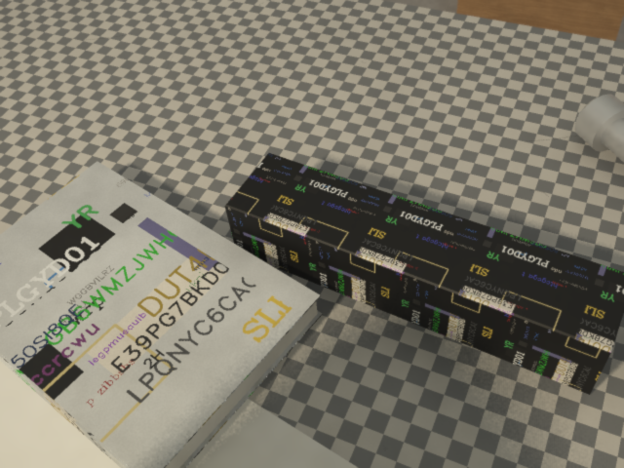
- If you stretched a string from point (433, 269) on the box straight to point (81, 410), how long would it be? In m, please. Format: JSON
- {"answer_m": 0.178}
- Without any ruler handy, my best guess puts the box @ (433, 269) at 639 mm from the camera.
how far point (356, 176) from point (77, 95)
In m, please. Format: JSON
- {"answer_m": 0.225}
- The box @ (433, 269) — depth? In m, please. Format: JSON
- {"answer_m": 0.328}
